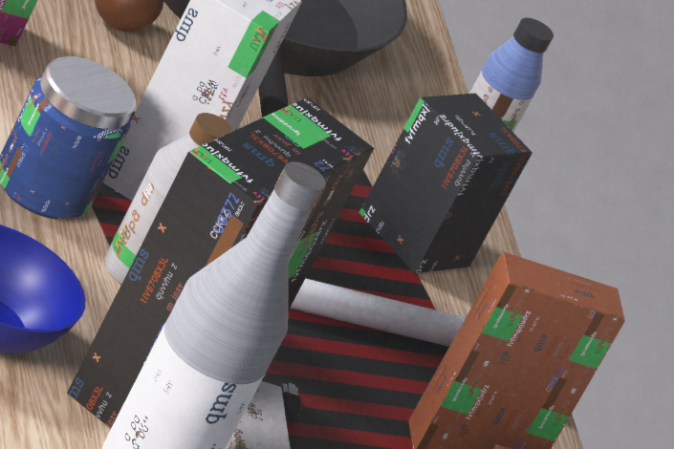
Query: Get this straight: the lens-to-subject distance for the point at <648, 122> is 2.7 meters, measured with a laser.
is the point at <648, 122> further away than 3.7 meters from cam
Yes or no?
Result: no
